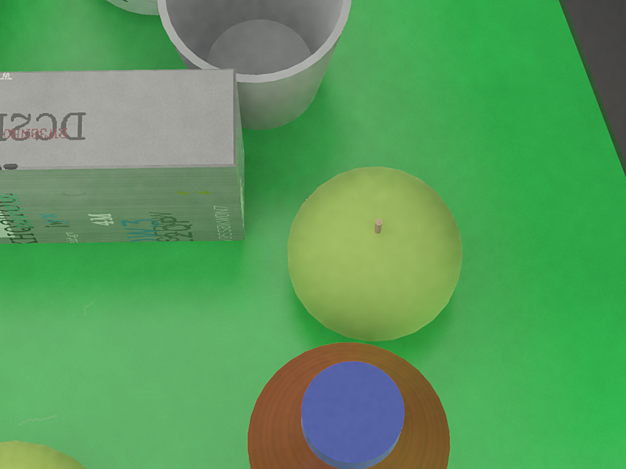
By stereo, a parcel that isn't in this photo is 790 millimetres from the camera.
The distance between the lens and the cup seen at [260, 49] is 701 millimetres.
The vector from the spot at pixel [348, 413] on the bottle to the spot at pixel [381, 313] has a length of 127 millimetres.
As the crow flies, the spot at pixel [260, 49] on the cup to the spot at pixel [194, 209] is 92 millimetres.
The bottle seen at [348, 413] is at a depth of 499 millimetres.
